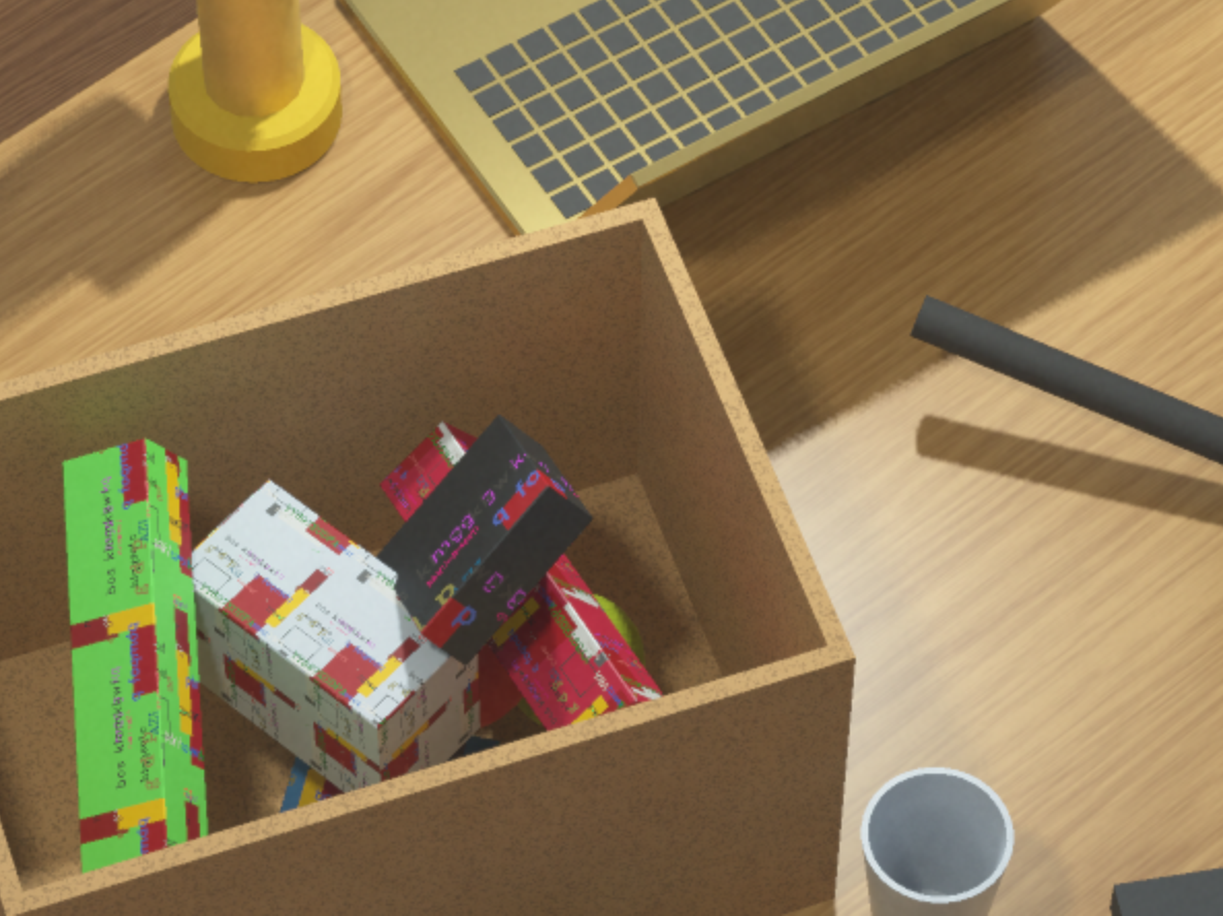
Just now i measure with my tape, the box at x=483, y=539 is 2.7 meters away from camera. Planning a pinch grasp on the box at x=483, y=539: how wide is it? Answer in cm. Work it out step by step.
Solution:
Distance ≈ 270.0 cm (your figure)
Endpoints: (412, 621), (551, 460)
Size in pixels = √((551 - 412)² + (621 - 460)²) = 213 px
Focal length ≈ 5190 px
Actual size = distance · size in pixels / focal length = 270.0 · 213 / 5190 = 11.1 cm
